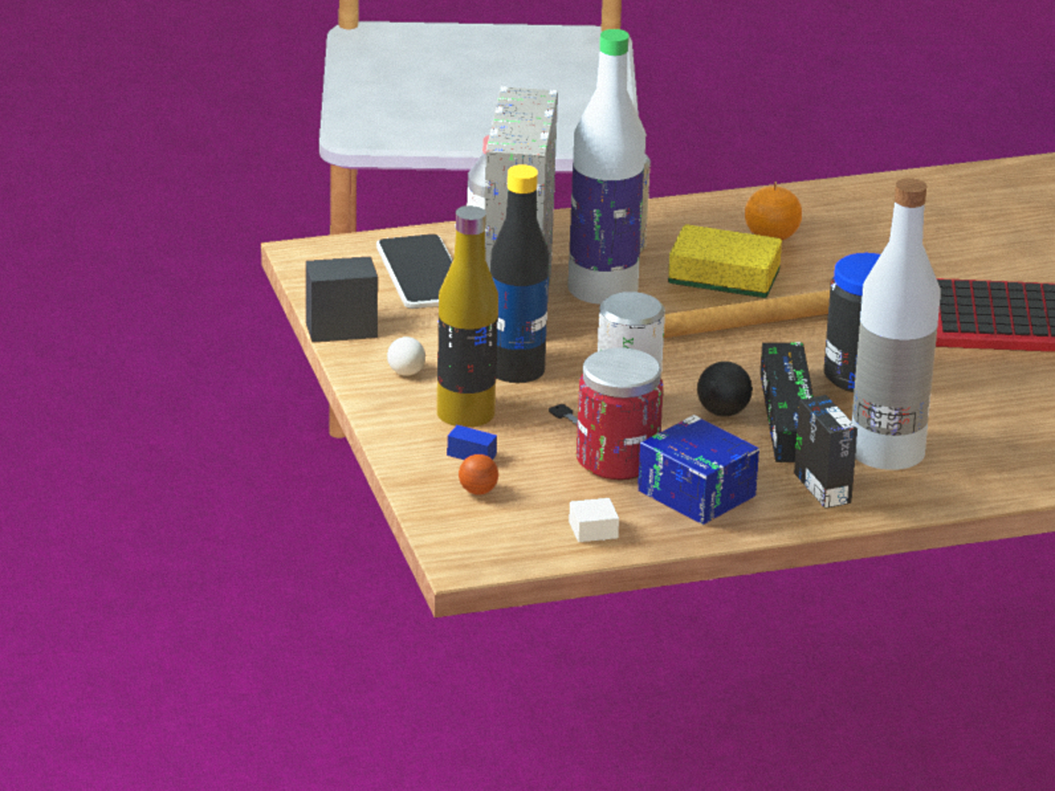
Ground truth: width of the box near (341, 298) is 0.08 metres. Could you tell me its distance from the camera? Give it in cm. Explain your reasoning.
Actual span = 8.0 cm (your figure)
Opposite edges: (305, 301), (376, 296)
Span in pixels = √((376 − 305)² + (301 − 296)²) = 71 px
Focal length ≈ 3830 px
Depth = focal length × actual span ÷ span in pixels = 3830 × 8.0 ÷ 71 = 431.5 cm
